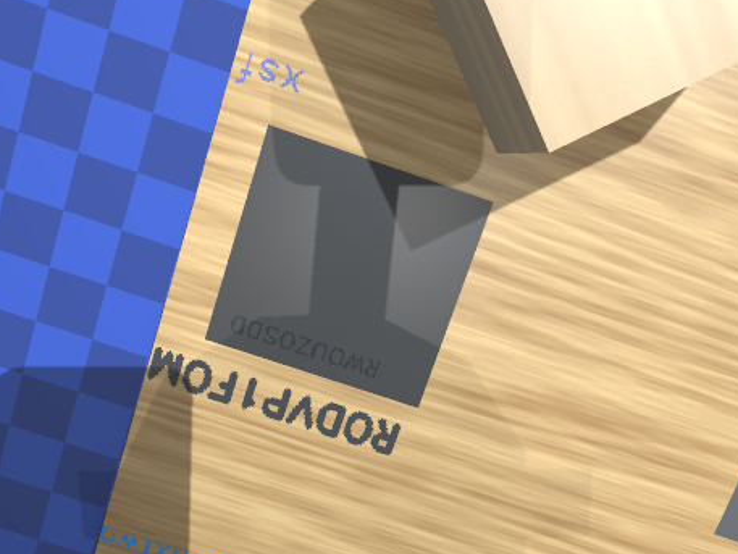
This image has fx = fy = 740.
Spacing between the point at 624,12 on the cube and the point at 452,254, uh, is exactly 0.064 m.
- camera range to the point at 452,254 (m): 0.152
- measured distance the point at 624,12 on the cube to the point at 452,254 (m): 0.064
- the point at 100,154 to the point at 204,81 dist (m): 0.026
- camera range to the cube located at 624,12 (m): 0.098
